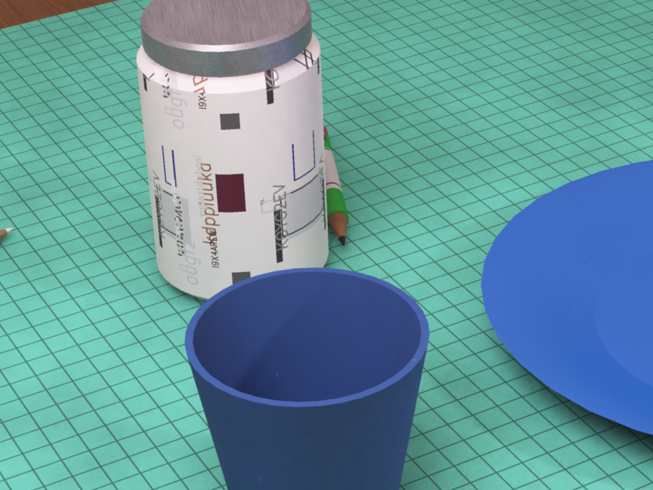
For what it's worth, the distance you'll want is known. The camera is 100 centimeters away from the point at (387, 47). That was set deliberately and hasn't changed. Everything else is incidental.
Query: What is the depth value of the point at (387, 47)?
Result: 100 centimeters
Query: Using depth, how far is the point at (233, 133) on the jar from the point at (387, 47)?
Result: 28 centimeters
